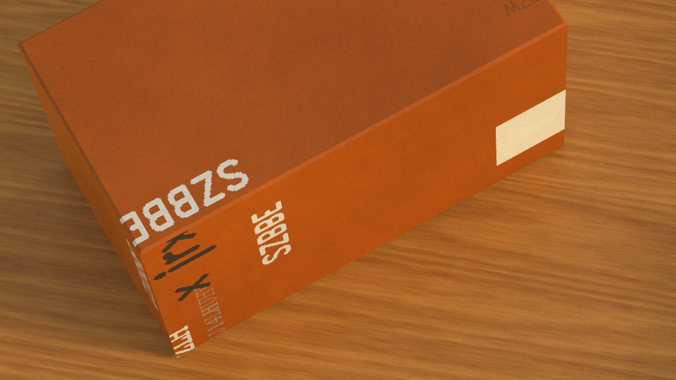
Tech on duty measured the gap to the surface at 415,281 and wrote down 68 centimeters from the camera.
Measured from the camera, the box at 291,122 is 62 centimeters away.
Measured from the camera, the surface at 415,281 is 68 centimeters away.
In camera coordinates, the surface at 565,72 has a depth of 65 centimeters.
